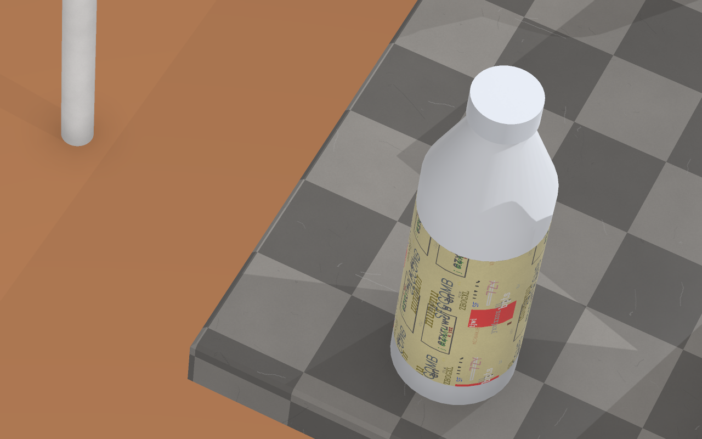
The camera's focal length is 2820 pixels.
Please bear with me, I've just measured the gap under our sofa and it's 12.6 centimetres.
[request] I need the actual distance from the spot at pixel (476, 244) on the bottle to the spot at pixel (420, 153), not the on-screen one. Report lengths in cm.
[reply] 18.4 centimetres
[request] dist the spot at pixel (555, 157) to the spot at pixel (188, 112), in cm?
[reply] 113.7 centimetres
